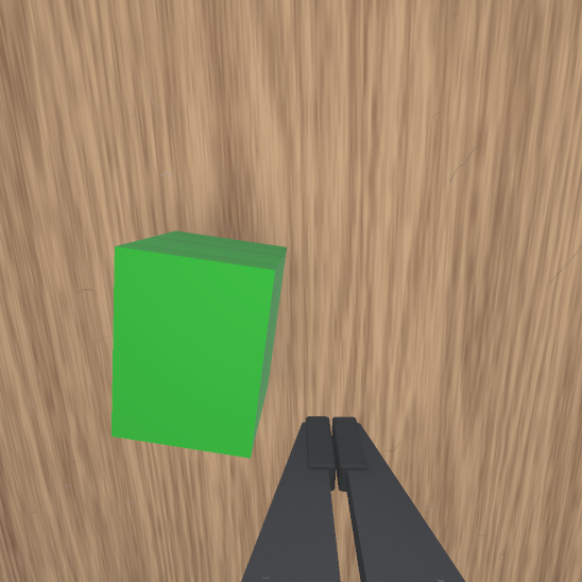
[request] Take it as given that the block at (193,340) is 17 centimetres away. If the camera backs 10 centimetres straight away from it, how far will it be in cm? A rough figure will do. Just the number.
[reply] 27
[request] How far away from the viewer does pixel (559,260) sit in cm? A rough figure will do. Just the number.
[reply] 22
